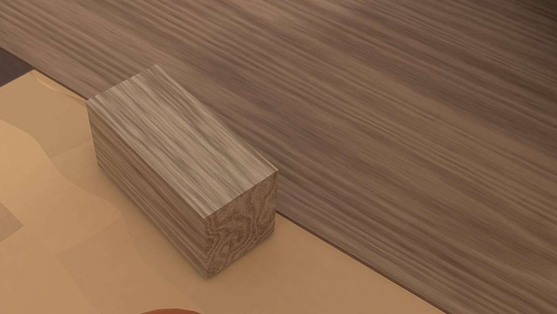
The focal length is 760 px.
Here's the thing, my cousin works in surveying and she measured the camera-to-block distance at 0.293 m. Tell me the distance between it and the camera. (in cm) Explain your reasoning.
Depth = 29.3 cm (as stated)
There's nothing to calculate: the depth is 29.3 cm.
